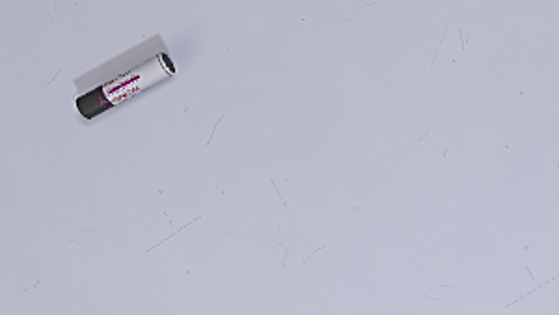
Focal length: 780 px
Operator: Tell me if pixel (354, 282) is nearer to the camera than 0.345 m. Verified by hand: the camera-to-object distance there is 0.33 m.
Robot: Yes
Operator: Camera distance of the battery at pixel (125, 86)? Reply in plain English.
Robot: It's 0.324 m away.
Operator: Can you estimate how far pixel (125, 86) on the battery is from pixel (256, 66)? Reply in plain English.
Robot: 0.052 m
